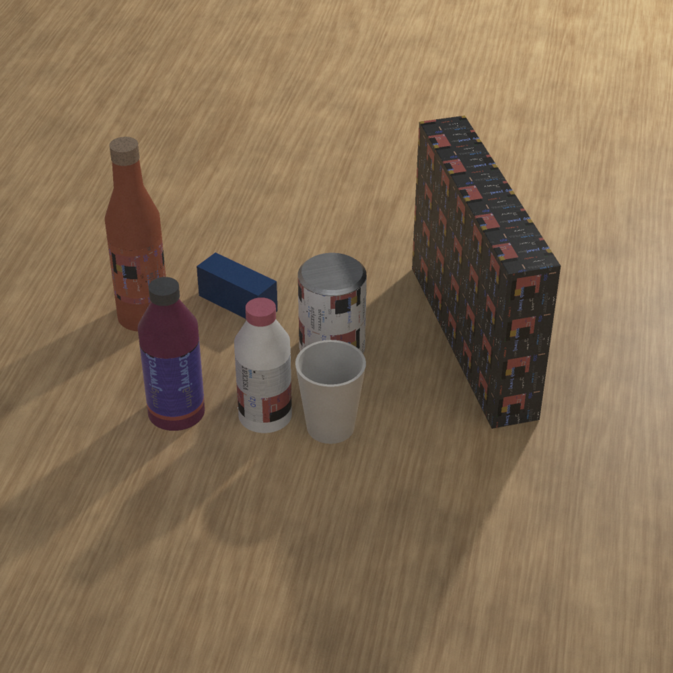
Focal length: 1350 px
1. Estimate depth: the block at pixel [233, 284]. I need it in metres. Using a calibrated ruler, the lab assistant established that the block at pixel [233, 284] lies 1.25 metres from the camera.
That's 1.25 metres.
